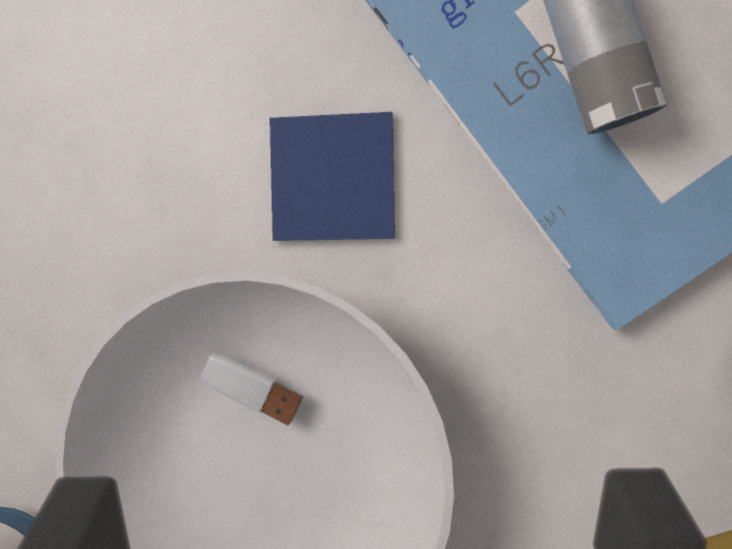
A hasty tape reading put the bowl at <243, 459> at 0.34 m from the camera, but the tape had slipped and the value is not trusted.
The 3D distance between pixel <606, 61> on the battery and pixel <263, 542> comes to 0.217 m.
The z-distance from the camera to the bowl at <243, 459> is 0.273 m.
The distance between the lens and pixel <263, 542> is 0.273 m.
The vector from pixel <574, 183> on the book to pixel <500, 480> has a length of 0.114 m.
